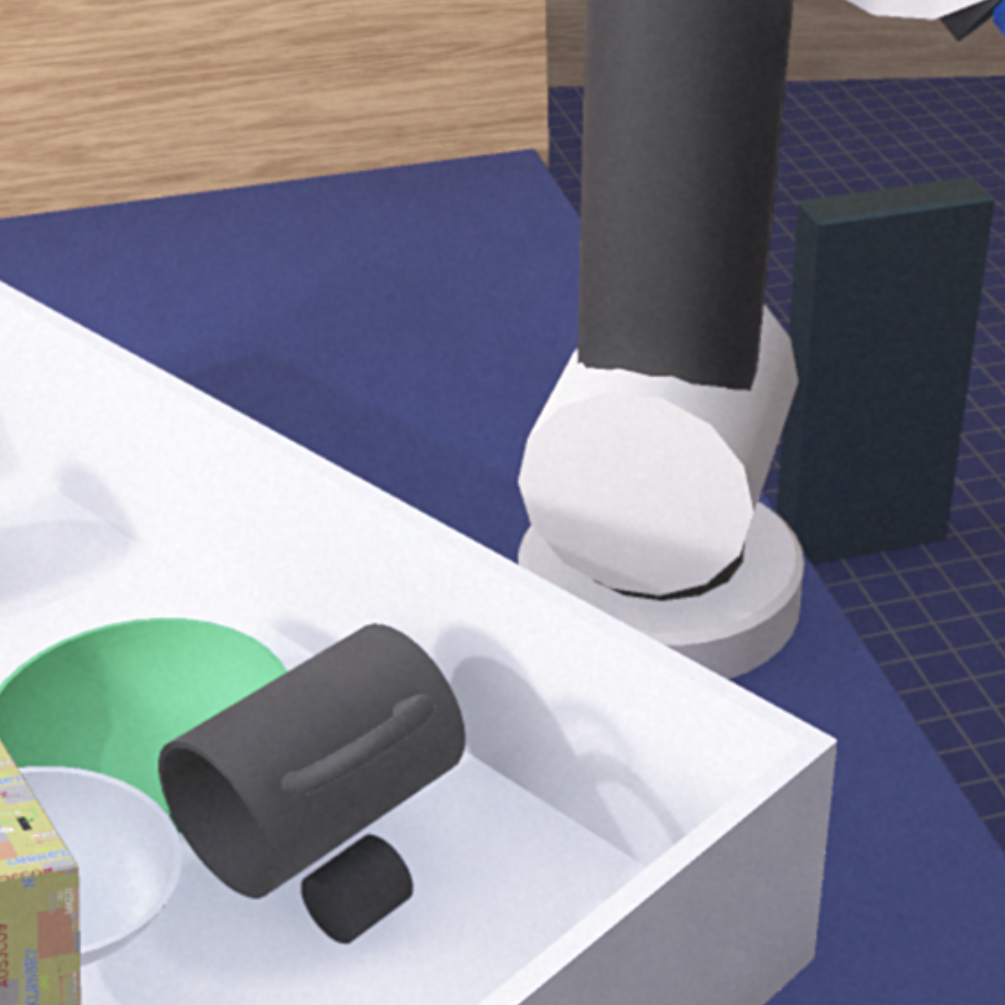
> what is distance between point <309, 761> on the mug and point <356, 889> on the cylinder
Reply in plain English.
The direct distance between point <309, 761> on the mug and point <356, 889> on the cylinder works out to 2.4 inches.
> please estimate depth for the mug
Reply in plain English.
Measured from the camera, the mug is 28.4 inches away.
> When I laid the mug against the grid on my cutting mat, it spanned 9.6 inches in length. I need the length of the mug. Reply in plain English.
The true length of the mug, not its pixel size, is 9.6 inches.
